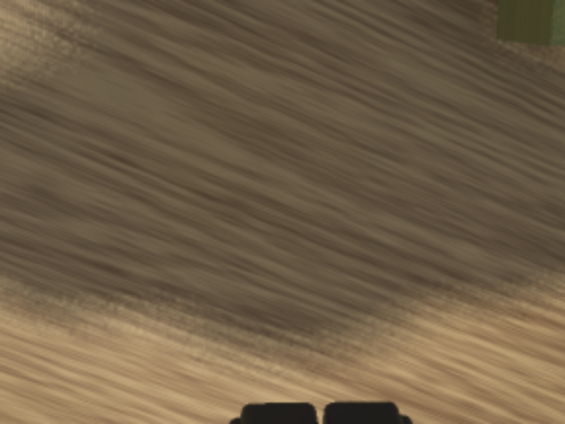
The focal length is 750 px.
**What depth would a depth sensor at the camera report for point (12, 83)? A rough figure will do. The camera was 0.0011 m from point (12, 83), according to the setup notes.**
Roughly 0.17 m. The 0.0011 m figure must have the wrong number or unit.

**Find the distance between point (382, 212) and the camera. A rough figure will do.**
about 0.19 m

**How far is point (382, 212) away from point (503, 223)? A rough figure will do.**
about 0.03 m

